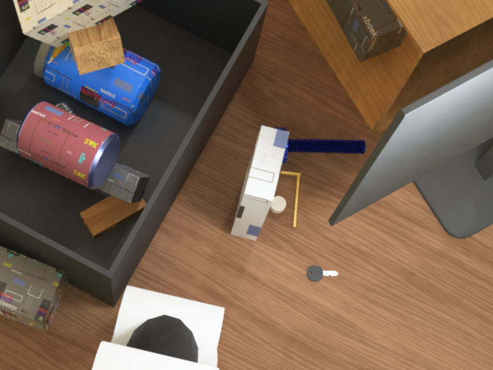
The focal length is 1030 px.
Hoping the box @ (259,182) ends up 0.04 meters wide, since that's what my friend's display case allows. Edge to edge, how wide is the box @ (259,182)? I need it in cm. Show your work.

Distance from the camera ≈ 120.7 cm
Edges: (245, 179), (276, 187)
Apparent size = sqrt((276 - 245)^2 + (187 - 179)^2) = 32 px
Physical size = distance from the camera * apparent size / focal length = 120.7 * 32 / 1030 = 3.7 cm
